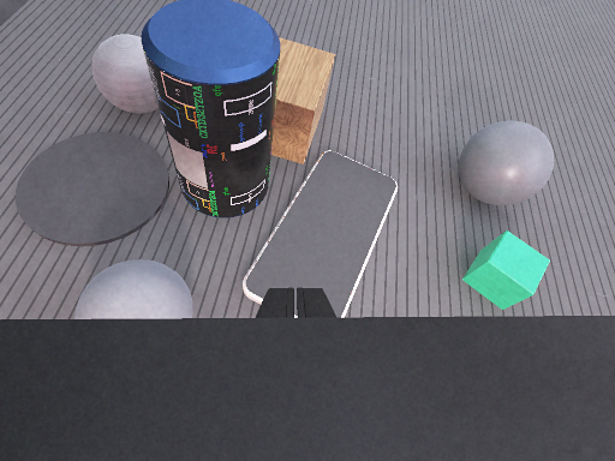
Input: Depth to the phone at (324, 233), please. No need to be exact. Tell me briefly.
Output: Roughly 0.26 m.
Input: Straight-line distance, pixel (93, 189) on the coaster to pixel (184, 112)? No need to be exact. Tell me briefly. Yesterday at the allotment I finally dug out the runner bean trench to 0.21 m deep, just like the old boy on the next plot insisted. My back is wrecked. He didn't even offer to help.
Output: Just about 0.12 m.
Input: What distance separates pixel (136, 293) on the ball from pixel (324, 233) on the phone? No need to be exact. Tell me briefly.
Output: About 0.13 m.
